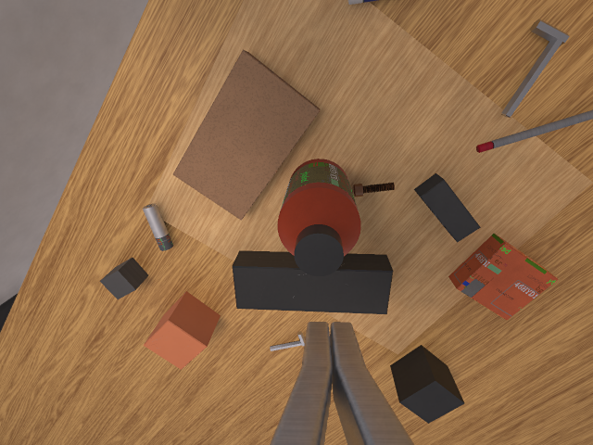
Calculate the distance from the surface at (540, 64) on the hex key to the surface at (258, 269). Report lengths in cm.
29.4
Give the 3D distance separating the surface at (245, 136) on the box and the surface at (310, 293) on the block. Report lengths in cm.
16.6
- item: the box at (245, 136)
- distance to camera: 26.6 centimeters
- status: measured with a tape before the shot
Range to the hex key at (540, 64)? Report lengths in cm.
24.2
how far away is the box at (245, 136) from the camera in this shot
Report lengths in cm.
26.6
